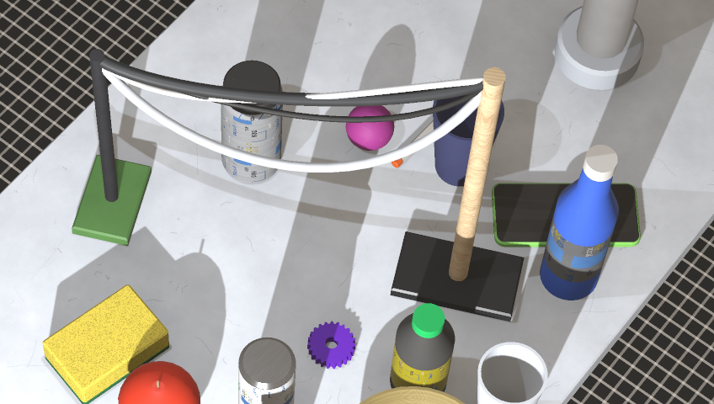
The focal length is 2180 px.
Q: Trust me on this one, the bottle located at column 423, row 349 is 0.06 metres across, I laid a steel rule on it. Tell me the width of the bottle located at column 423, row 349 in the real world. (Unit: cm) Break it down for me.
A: Real span = 6.0 cm (given)
There's nothing to calculate: the width is 6.0 cm.
